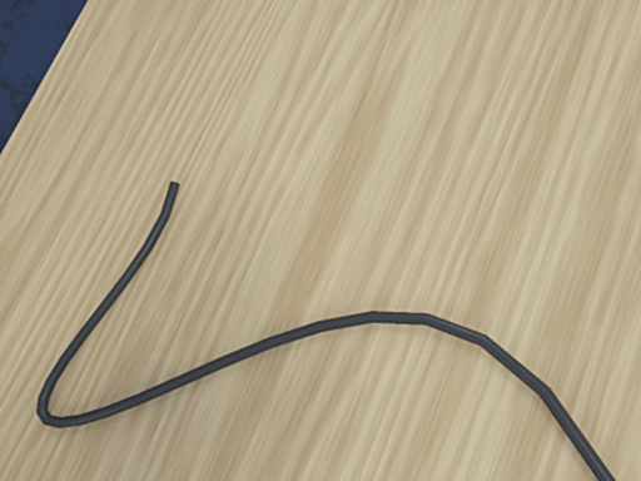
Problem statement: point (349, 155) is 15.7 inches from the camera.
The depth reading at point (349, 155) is 15.7 inches.
